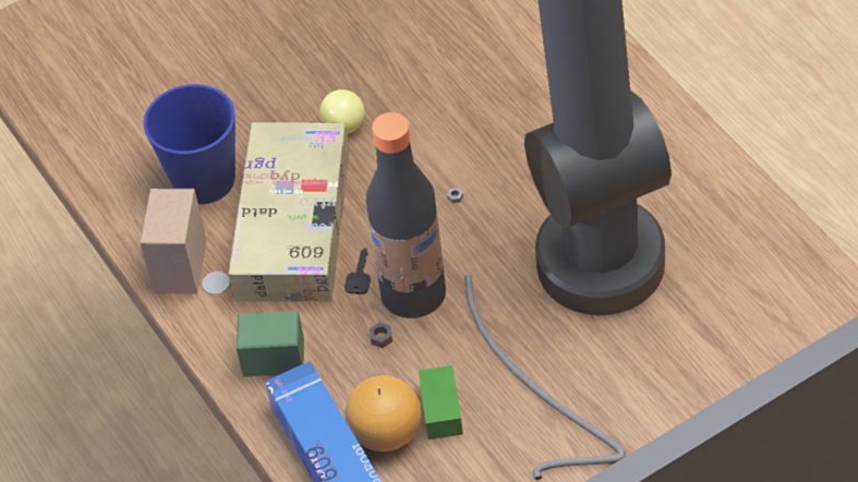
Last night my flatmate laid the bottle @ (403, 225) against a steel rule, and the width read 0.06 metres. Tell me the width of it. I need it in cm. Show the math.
Real size ≈ 6.0 cm (as stated)
No estimate is needed, so the answer is 6.0 cm.
